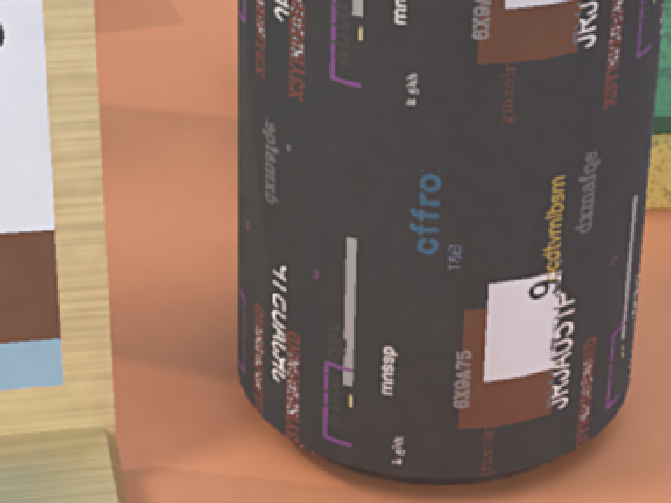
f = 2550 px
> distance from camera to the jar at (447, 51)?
428 millimeters
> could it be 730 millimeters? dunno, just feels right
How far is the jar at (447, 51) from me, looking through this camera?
428 millimeters
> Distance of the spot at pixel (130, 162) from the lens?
587 millimeters
